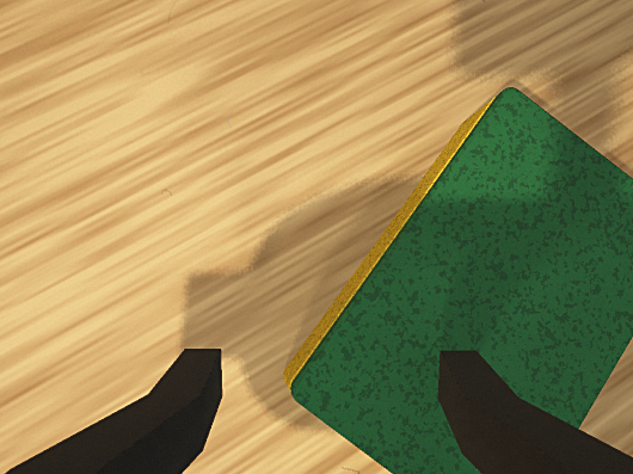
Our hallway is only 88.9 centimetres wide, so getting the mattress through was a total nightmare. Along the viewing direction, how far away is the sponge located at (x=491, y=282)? 14.8 centimetres
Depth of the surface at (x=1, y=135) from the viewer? 16.6 centimetres
